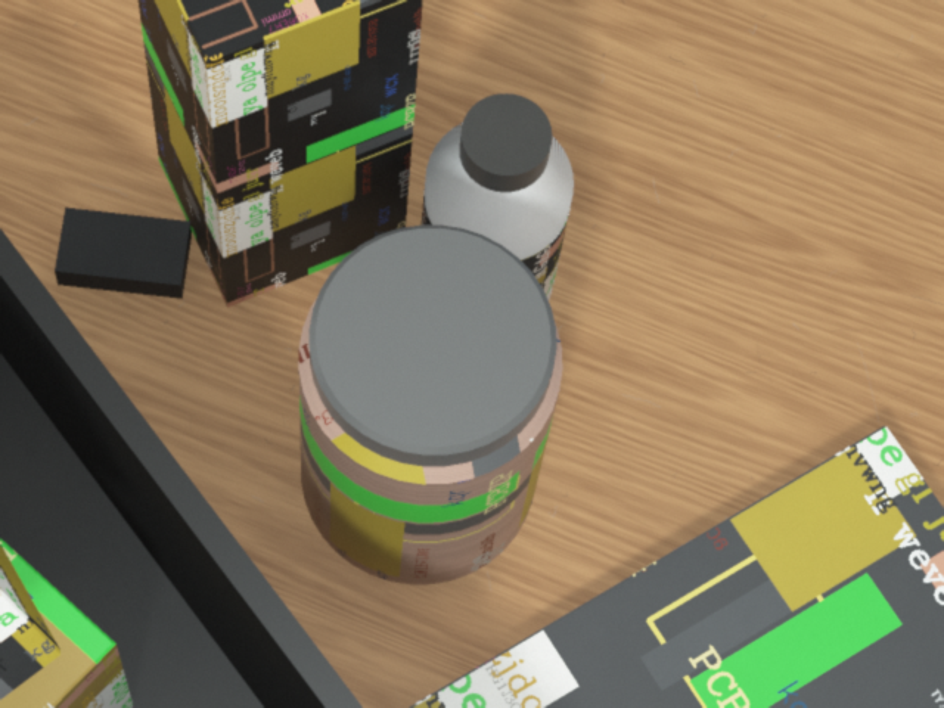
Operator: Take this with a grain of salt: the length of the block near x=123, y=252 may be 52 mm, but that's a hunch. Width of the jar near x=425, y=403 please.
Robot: ~81 mm
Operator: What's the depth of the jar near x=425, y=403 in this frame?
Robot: ~810 mm
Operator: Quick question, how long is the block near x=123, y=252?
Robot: ~47 mm
